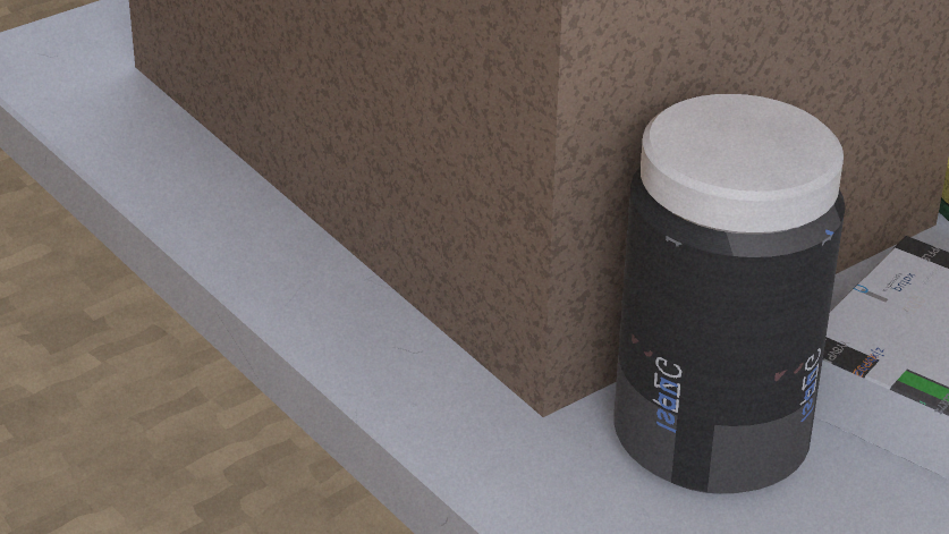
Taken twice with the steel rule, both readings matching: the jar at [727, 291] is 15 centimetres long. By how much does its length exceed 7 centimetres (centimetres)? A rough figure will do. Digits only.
8
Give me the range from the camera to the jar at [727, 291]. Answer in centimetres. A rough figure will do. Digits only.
61
